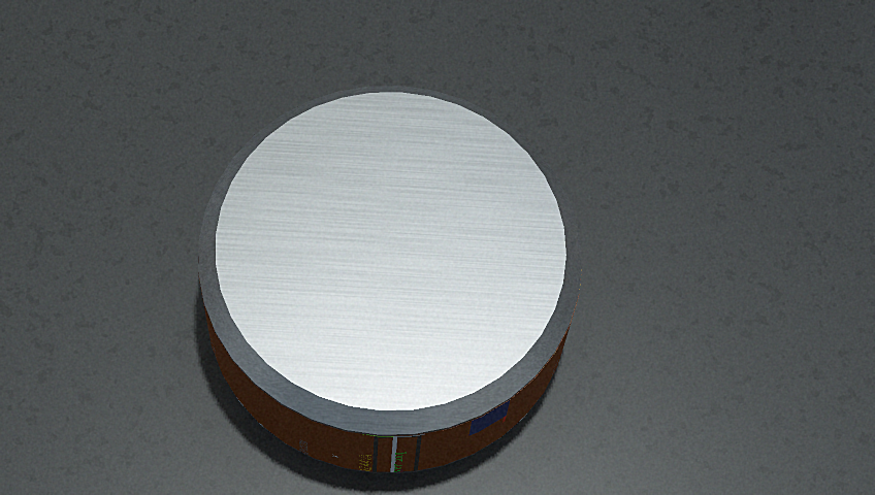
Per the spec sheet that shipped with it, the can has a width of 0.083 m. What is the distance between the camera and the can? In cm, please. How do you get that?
Physical span ~ 8.3 cm (as stated)
Opposite edges: (199, 279), (580, 279)
Span in the image = 580 - 199 = 381 px
Focal length ~ 1790 px
Distance from the camera = focal length * physical span / span in the image = 1790 * 8.3 / 381 = 39.0 cm
